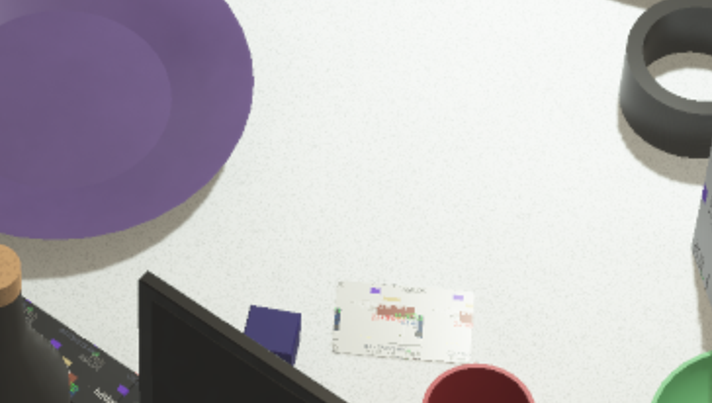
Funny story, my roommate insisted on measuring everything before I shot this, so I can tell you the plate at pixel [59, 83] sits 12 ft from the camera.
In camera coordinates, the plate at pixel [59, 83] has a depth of 12 ft.
